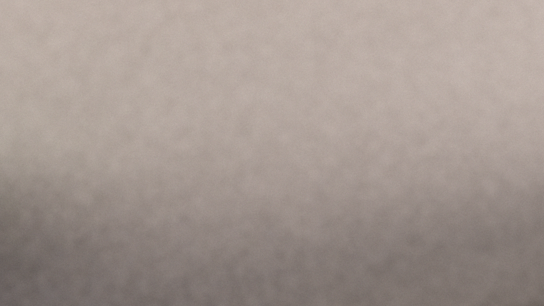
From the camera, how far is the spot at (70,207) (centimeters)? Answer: That's 45.1 centimeters.
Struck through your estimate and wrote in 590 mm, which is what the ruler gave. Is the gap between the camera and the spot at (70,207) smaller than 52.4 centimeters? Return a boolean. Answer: false
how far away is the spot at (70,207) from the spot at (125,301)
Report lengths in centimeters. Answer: It comes to 7.7 centimeters.
